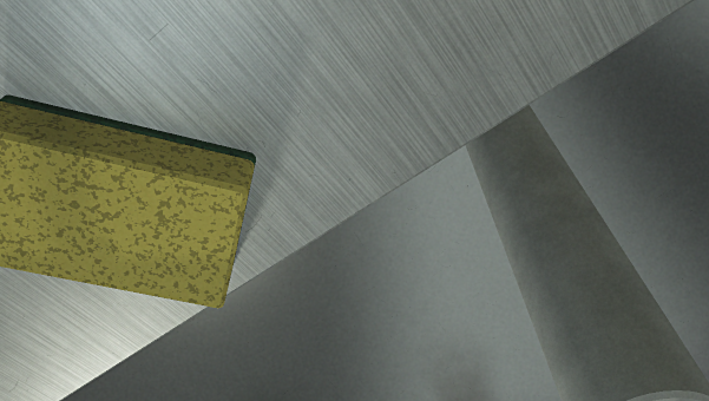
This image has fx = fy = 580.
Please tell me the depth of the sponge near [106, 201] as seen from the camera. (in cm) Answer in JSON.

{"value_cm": 24.1}

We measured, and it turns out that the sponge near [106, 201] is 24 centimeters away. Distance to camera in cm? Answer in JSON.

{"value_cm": 24}

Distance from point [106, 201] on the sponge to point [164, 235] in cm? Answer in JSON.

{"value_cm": 2.7}

